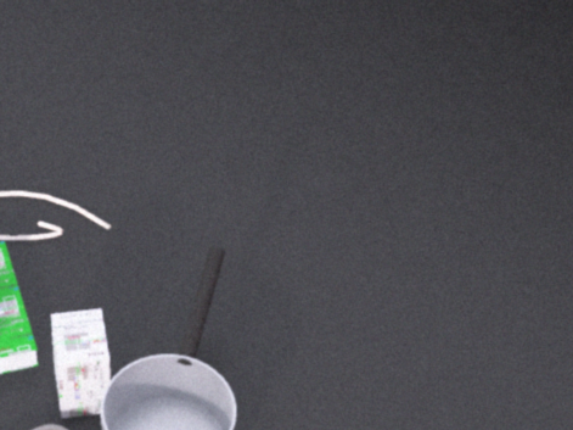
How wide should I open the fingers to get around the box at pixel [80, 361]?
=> I'd say 0.07m.
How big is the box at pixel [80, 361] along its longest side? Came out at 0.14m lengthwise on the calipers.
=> Using the given value, 0.14m.
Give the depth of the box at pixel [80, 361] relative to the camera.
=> 1.98m.
